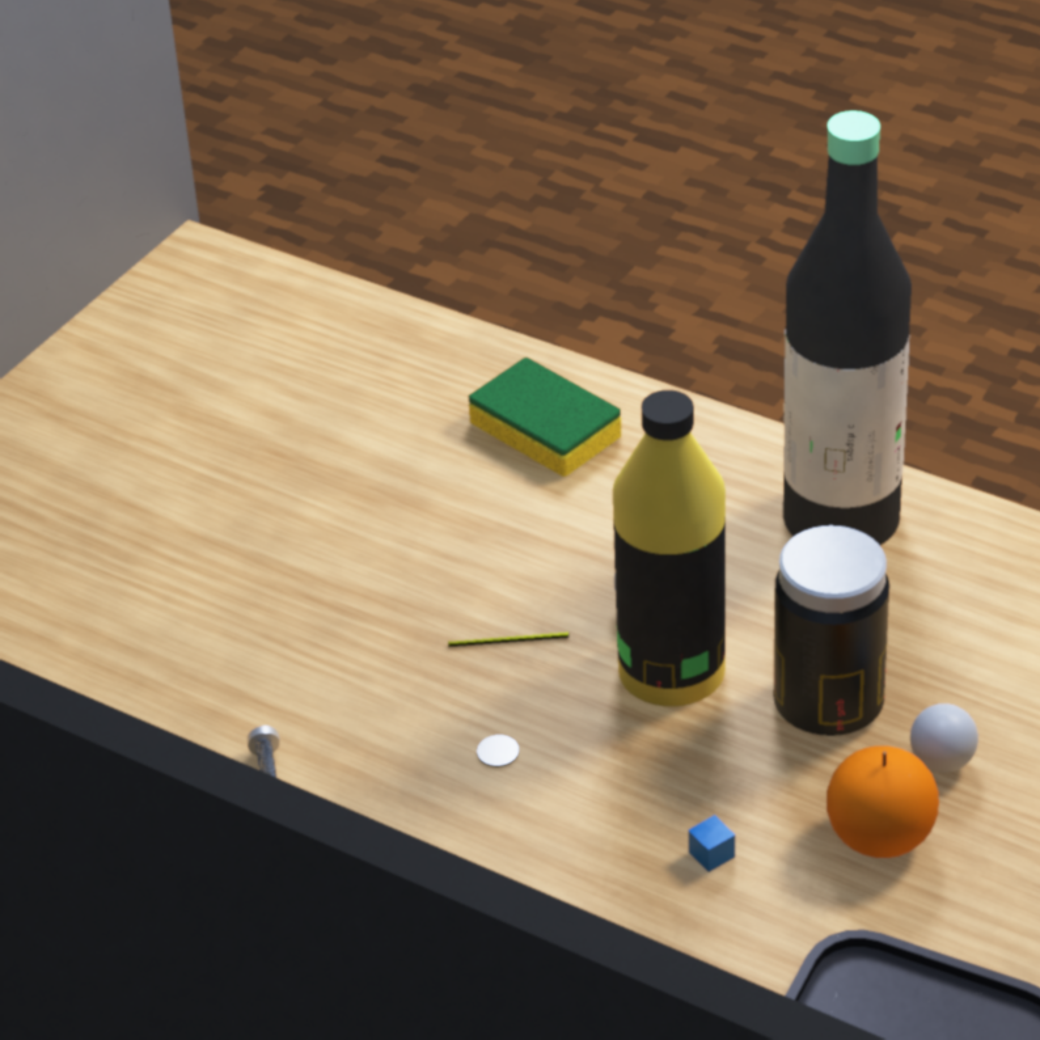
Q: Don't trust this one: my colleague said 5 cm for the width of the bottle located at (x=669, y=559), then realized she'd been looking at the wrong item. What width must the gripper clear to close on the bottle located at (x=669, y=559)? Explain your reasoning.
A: Depth: about 169.7 cm
Edge pixels: (614, 548), (724, 548)
Span in pixels = 724 - 614 = 110 px
Focal length: about 2930 px
Actual span = depth * span in pixels / focal length = 169.7 * 110 / 2930 = 6.4 cm
